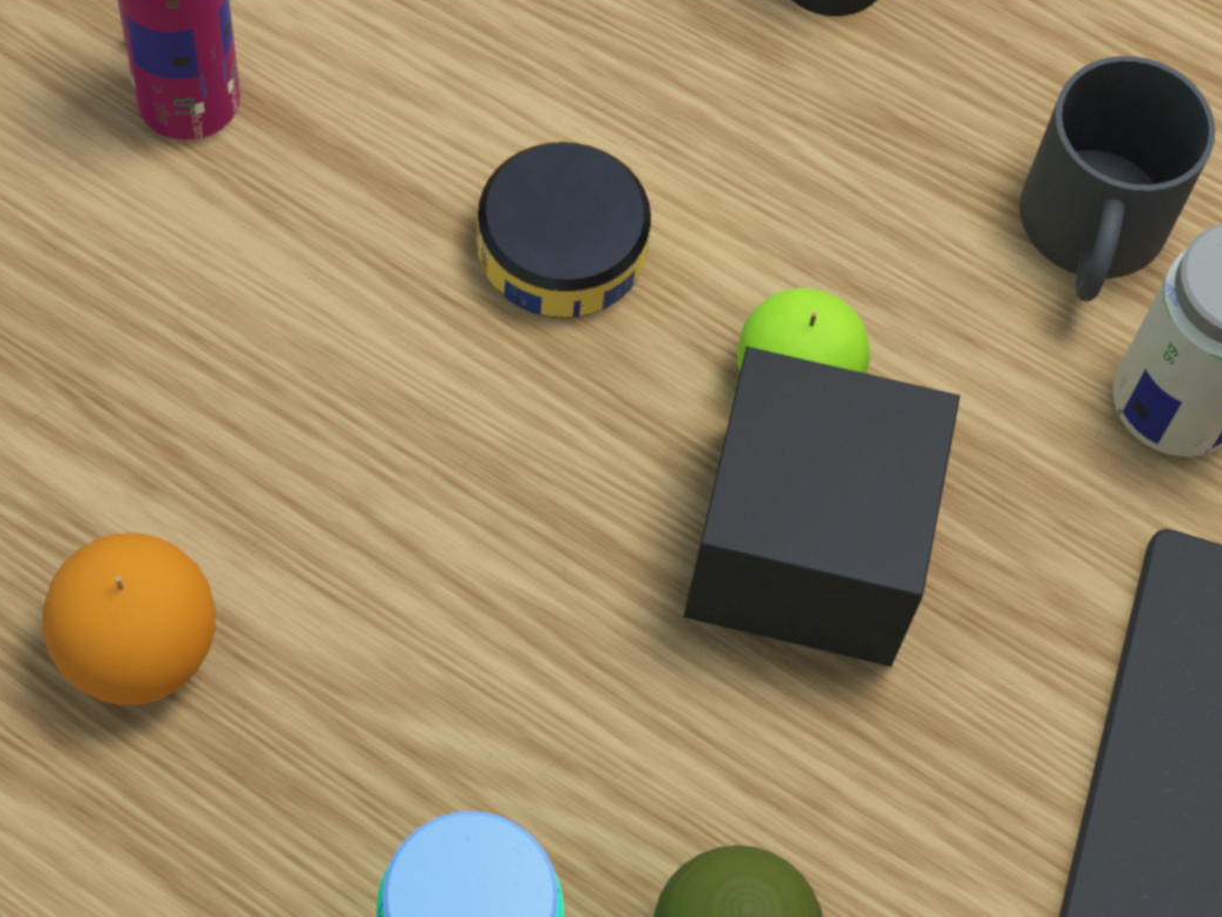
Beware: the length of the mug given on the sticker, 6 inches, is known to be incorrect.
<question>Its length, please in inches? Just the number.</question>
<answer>4</answer>
